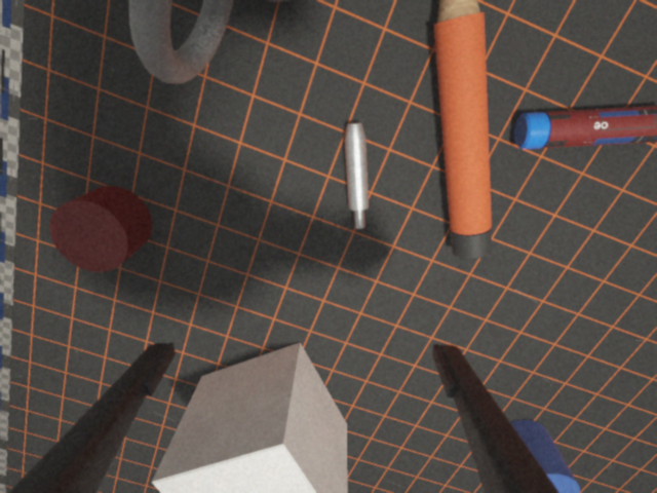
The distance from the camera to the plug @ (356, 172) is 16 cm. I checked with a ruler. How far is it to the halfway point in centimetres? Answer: 8 cm.
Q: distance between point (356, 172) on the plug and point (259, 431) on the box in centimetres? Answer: ~11.6 cm.
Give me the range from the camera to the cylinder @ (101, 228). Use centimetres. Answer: ~15.9 cm.
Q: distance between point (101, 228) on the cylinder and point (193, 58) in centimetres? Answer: ~8.3 cm.
